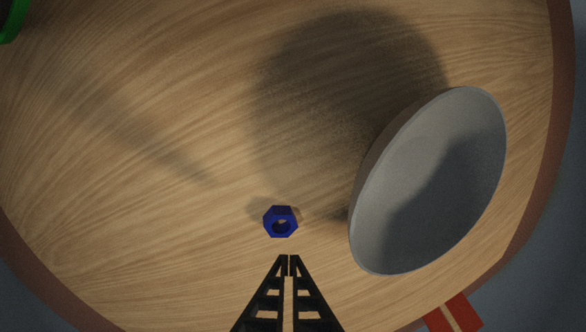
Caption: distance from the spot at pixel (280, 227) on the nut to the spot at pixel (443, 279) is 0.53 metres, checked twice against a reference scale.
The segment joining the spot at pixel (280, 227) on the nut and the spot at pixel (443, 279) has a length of 0.53 metres.
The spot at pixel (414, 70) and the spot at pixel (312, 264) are 0.273 metres apart.
